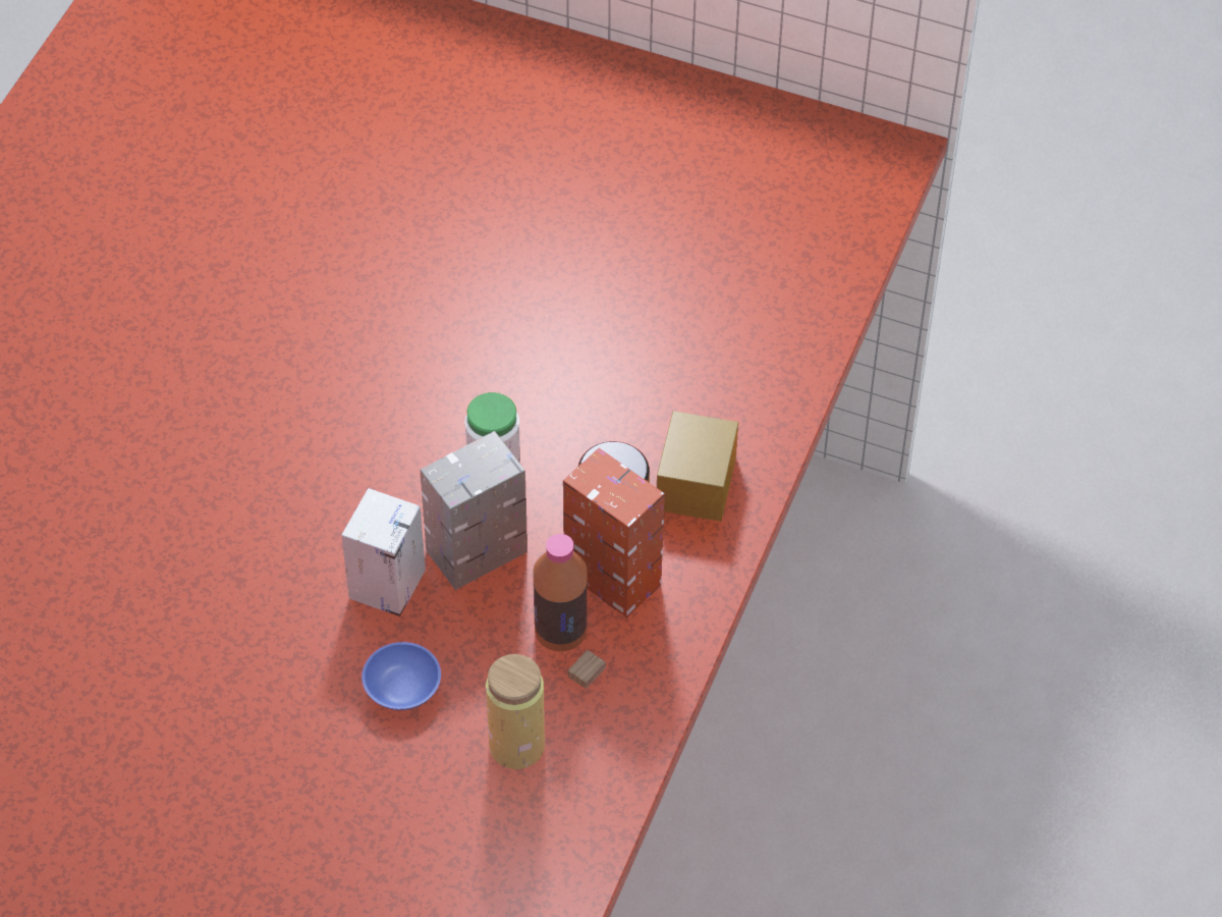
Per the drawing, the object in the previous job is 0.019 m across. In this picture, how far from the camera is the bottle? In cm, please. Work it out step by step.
True span ~ 5.9 cm
Edges: (534, 592), (587, 592)
Span in pixels = 587 - 534 = 53 px
Focal length ~ 2960 px
Depth = focal length * true span / span in pixels = 2960 * 5.9 / 53 = 329.5 cm
